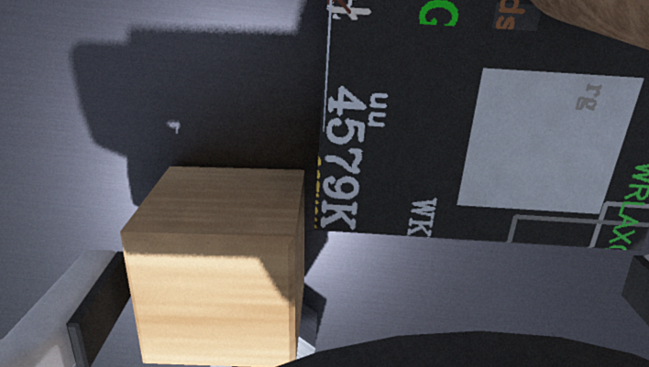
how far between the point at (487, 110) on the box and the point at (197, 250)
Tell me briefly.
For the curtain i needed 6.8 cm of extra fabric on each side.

Roughly 6 cm.

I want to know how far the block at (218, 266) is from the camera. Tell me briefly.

9.4 cm from the camera.

